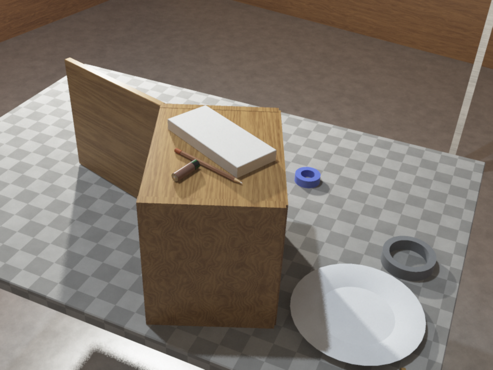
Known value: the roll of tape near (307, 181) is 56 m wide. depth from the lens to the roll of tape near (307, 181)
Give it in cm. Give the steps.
56 m can't be right, so I'll go by the picture.
True size ~ 5.6 cm
Opposite edges: (294, 177), (319, 177)
Size in the image = 319 - 294 = 25 px
Focal length ~ 610 px
Distance from the camera = focal length * true size / size in the image = 610 * 5.6 / 25 = 136.6 cm
